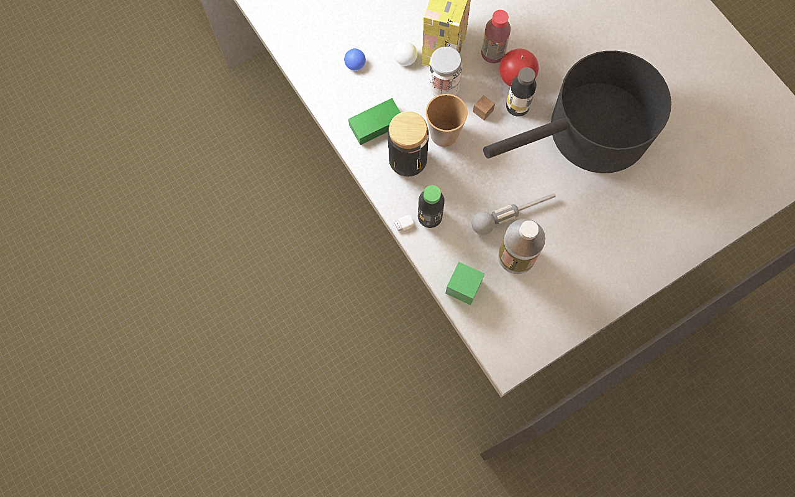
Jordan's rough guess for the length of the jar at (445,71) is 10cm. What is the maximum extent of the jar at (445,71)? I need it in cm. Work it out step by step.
Depth ≈ 149.9 cm
Edges: (444, 93), (447, 46)
Span in pixels = √((447 - 444)² + (93 - 46)²) = 47 px
Focal length ≈ 790 px
Physical span = depth · span in pixels / focal length = 149.9 · 47 / 790 = 8.9 cm
